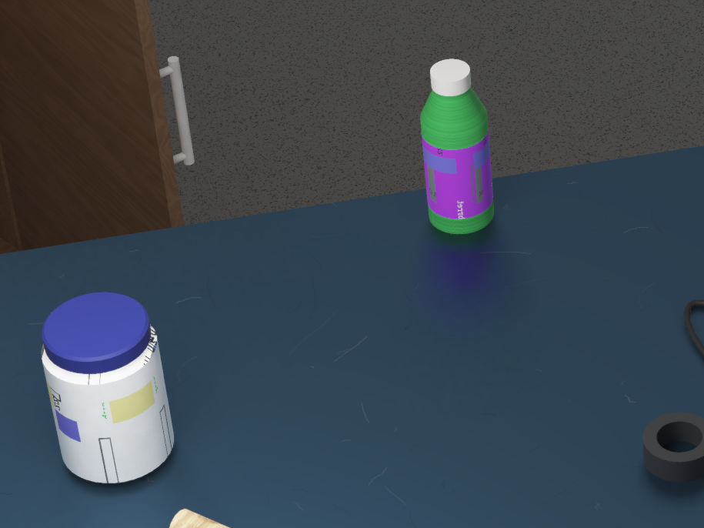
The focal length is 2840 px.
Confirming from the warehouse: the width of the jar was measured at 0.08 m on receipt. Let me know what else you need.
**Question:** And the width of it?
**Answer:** 0.08 m

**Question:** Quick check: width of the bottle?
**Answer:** 0.05 m

